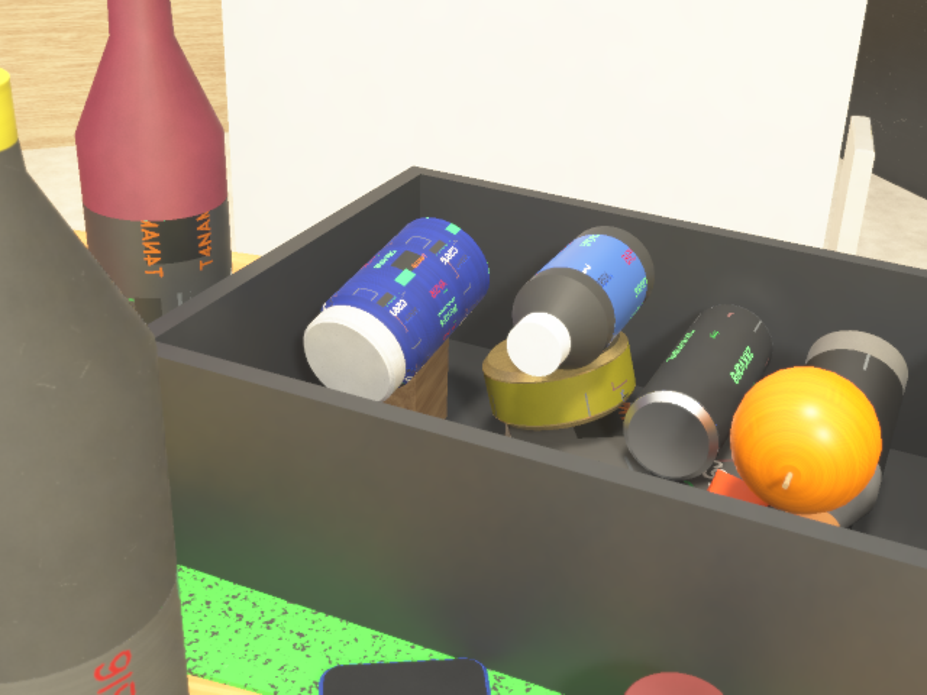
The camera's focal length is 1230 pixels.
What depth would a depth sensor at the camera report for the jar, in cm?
65.1
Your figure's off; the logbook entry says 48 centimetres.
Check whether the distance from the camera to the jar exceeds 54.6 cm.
No.
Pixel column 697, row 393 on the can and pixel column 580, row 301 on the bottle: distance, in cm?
5.9
